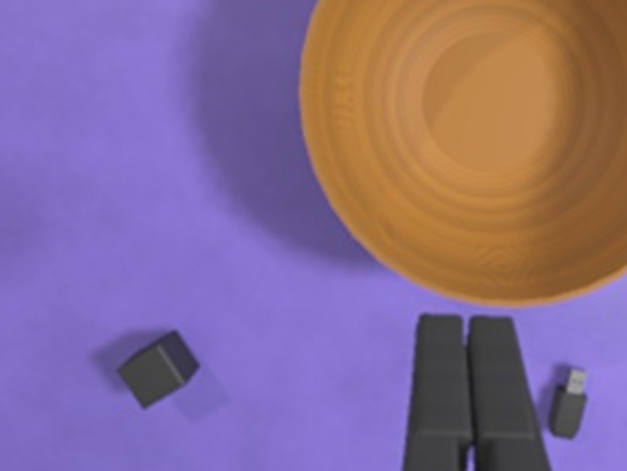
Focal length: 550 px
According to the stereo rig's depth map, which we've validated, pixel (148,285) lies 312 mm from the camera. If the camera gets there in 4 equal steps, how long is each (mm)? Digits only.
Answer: 78
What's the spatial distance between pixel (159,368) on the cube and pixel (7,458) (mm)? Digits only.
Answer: 107
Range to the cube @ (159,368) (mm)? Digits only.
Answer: 293
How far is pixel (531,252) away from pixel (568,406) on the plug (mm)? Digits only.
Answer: 95
